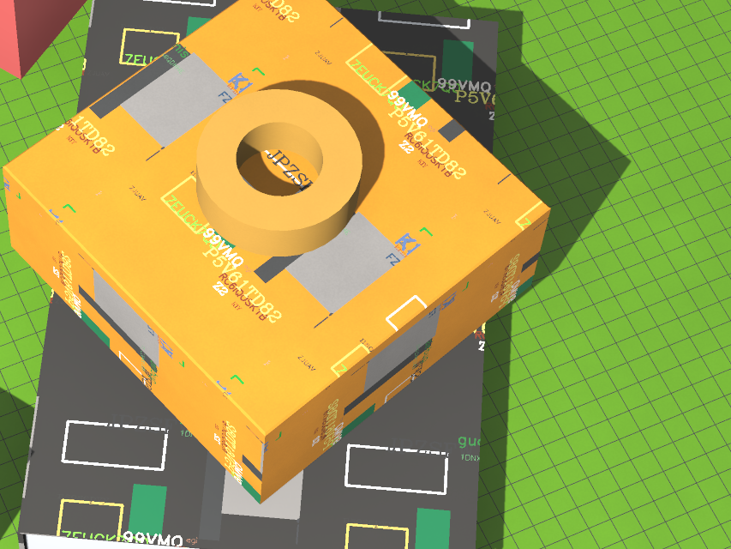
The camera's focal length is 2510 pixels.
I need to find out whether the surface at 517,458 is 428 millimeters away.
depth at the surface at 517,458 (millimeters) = 987
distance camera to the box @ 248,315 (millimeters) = 909
